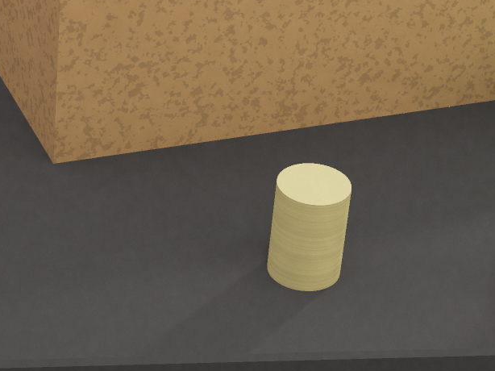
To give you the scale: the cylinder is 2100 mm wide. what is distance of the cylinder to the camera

Around 792 mm.

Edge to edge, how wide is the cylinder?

That 2100 mm doesn't fit this picture. I'd estimate 27 mm.

